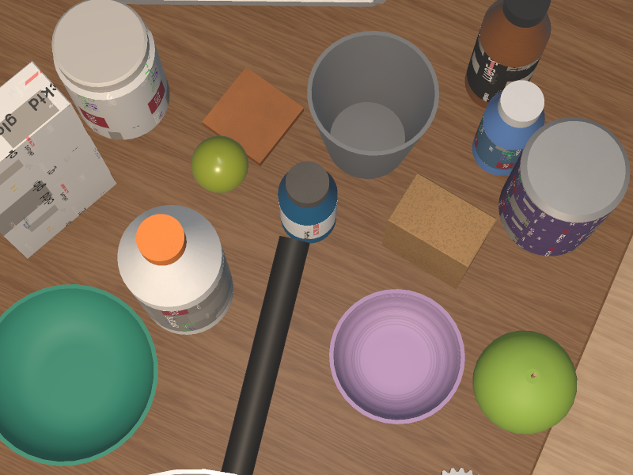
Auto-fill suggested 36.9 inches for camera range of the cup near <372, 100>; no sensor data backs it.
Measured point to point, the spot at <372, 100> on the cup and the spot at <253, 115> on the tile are 3.6 inches apart.
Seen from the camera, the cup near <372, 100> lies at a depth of 37.1 inches.
